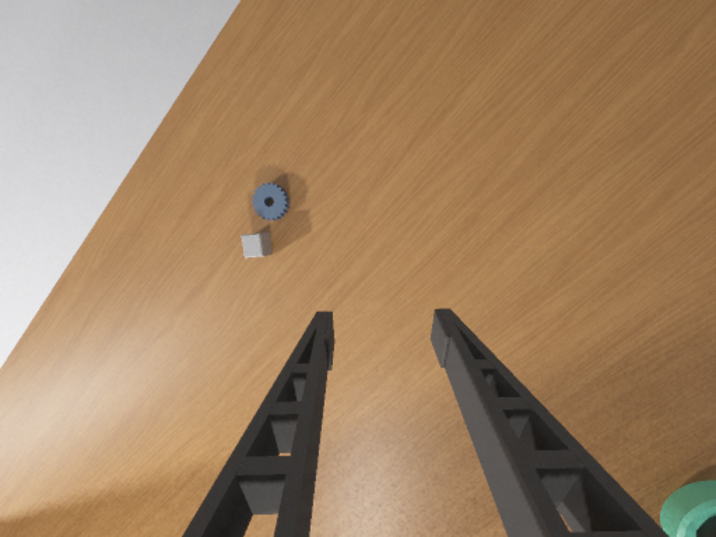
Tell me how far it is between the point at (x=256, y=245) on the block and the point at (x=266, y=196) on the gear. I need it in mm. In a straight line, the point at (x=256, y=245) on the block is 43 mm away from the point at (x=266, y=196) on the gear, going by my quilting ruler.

43 mm.

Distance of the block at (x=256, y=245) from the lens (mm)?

219 mm.

